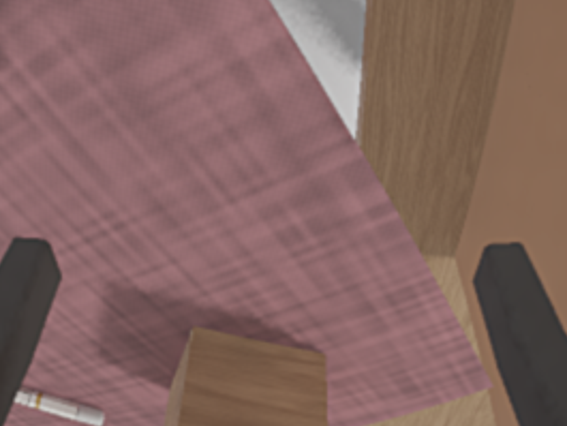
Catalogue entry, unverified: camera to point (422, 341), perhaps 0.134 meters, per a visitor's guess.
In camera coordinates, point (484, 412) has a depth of 1.636 meters.
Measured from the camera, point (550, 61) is 0.69 meters away.
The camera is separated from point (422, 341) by 0.231 meters.
